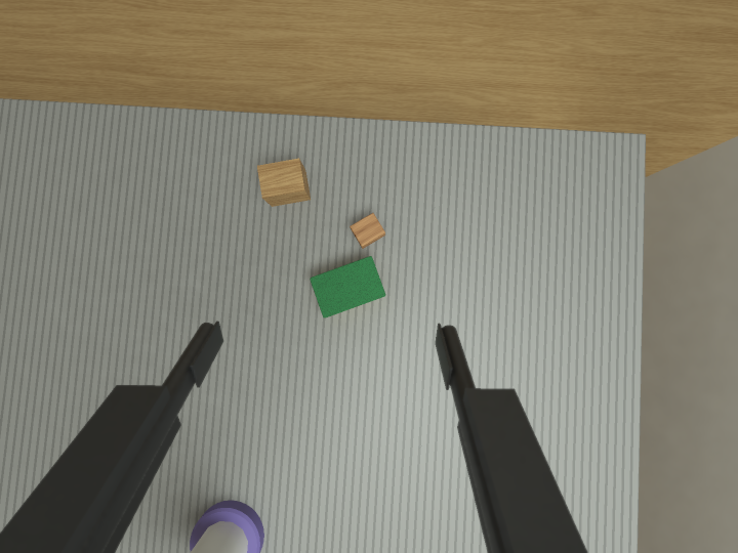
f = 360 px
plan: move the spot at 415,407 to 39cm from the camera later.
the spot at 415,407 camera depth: 48.1cm
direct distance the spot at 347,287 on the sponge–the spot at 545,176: 31.1cm
